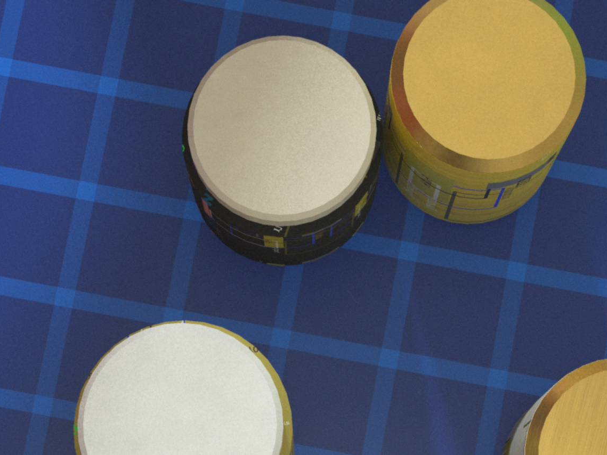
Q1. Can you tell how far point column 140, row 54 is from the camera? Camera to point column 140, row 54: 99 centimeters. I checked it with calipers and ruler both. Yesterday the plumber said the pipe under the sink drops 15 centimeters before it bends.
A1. 99 centimeters

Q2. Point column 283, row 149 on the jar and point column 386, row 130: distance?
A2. 6.4 centimeters

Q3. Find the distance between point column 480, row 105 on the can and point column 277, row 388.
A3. 11.8 centimeters

